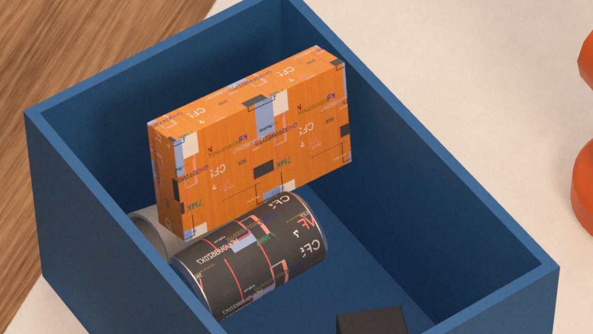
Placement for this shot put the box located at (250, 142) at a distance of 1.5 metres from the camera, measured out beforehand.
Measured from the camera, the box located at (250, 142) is 1.5 metres away.
